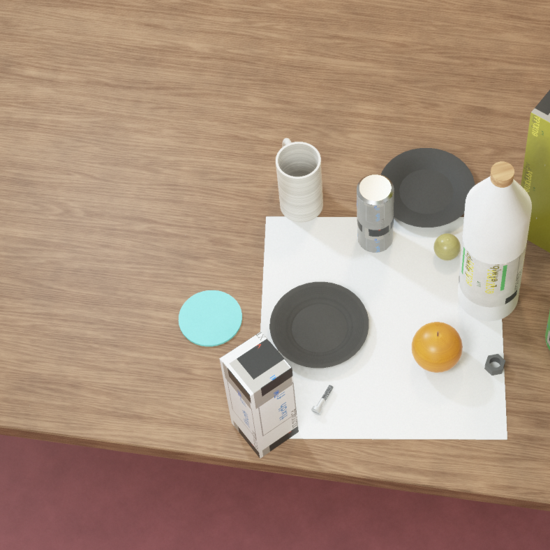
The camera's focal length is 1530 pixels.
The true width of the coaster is 0.3 ft.
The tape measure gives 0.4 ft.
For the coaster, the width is 0.4 ft.
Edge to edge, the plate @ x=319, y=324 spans 0.6 ft.
